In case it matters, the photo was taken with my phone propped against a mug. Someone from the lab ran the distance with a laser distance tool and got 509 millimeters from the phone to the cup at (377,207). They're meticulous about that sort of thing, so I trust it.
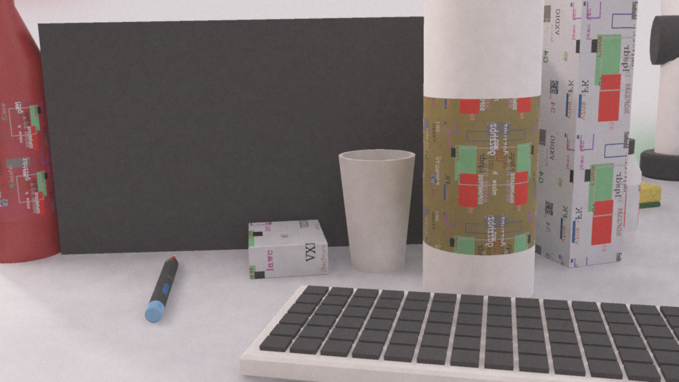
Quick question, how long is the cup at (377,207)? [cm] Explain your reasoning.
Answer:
Distance from the camera ≈ 50.9 cm (as stated)
Opposite edges: (376, 149), (376, 273)
Apparent span = 273 - 149 = 124 px
Focal length ≈ 690 px
Actual span = distance from the camera * apparent span / focal length = 50.9 * 124 / 690 = 9.1 cm
